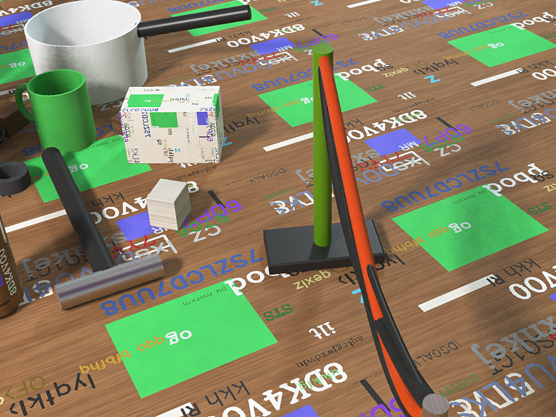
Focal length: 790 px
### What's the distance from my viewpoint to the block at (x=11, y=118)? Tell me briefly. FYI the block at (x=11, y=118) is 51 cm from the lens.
The camera is separated from the block at (x=11, y=118) by 51 cm.

